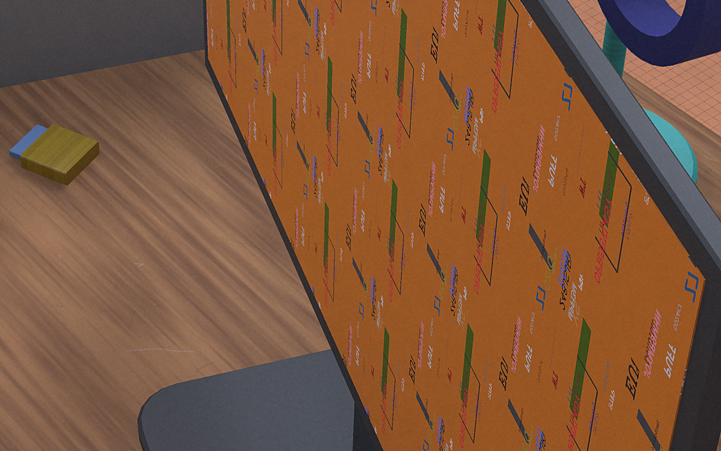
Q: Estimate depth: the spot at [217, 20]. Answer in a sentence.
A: That's 95.2 centimeters.
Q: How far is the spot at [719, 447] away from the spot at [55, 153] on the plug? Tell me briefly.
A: Around 40.4 centimeters, point to point.
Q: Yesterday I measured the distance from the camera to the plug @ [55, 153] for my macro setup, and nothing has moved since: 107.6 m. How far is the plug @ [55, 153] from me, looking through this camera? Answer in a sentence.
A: About 107.6 centimeters, going by the photo. Is 107.6 m a typo?
